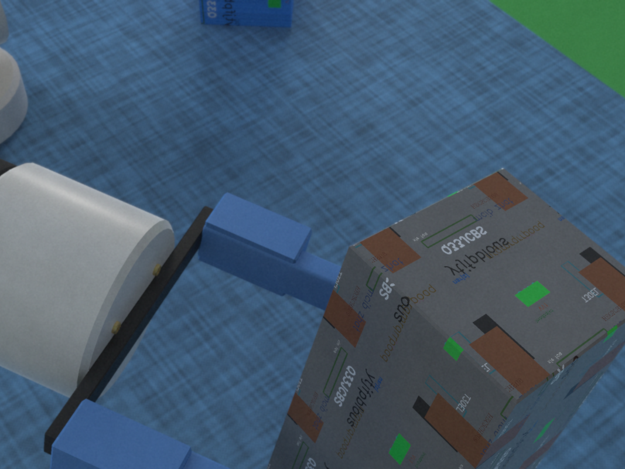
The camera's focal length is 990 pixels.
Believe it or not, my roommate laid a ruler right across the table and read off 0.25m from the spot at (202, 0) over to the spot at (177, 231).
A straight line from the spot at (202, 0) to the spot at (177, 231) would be 0.25m long.
